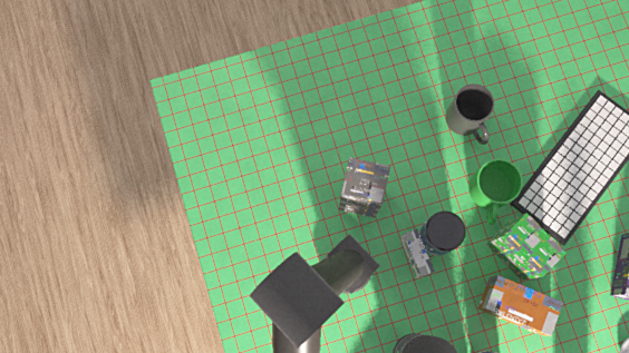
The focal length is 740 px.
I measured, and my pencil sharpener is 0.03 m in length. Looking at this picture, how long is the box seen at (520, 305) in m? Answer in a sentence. The overall length of the box seen at (520, 305) works out to 0.14 m.
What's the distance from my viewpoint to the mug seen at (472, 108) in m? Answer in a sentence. Along the camera's viewing axis, the mug seen at (472, 108) is 1.5 m out.
